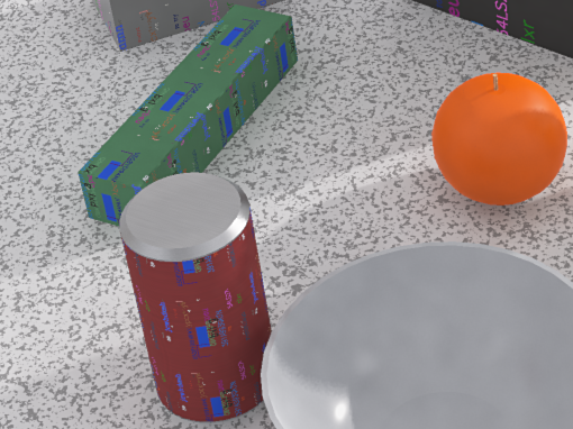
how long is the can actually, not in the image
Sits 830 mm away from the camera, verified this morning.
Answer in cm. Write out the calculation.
Depth = 83.0 cm (given)
Edge pixels: (176, 174), (225, 420)
Apparent span = √((225 - 176)² + (420 - 174)²) = 251 px
Focal length ≈ 1790 px
True span = depth · apparent span / focal length = 83.0 · 251 / 1790 = 11.6 cm
